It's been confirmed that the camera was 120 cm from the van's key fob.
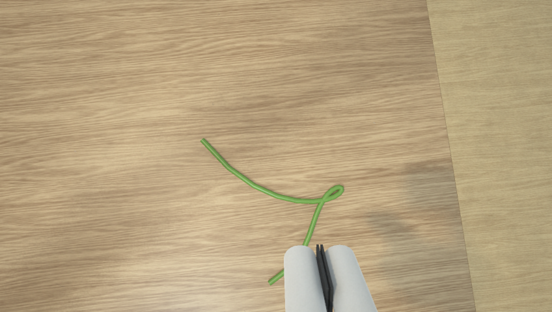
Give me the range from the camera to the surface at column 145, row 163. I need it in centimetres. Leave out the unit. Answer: 36.7
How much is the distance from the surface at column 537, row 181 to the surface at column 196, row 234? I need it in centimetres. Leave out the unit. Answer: 135.6
